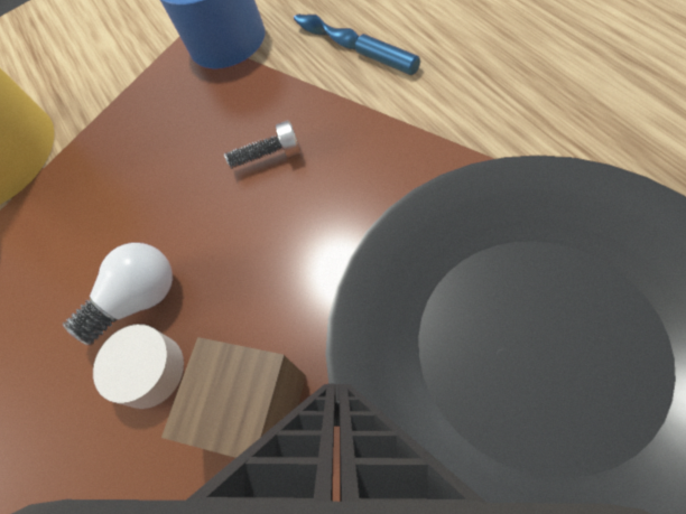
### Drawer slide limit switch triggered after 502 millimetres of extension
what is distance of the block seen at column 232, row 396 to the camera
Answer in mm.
174

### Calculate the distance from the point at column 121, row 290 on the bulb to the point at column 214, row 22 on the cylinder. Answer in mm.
169

